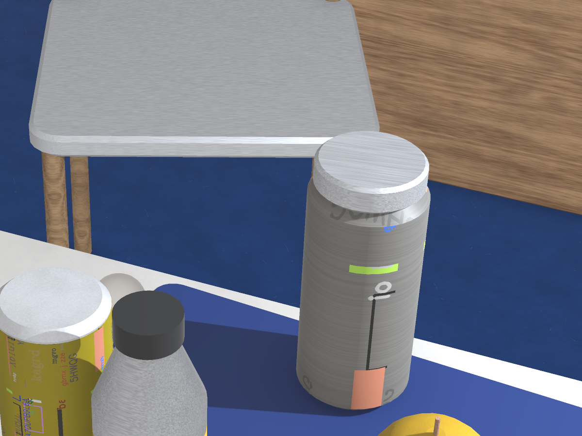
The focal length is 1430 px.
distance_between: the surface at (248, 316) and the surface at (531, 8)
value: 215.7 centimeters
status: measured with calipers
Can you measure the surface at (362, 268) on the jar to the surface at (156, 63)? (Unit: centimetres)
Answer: 169.1
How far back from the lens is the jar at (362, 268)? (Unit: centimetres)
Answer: 97.9
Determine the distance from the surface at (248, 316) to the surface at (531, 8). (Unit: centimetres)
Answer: 215.7
